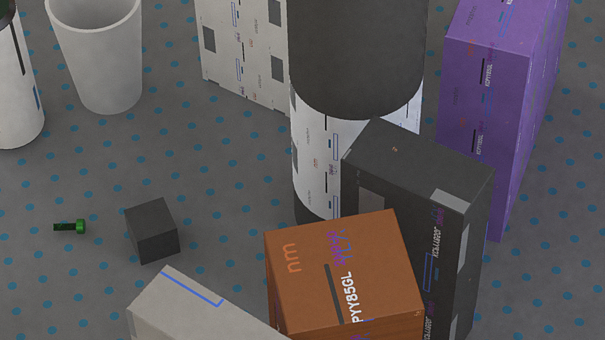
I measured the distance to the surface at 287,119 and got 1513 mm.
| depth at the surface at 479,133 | 1293 mm |
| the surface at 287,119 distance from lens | 1513 mm |
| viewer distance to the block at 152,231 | 1377 mm |
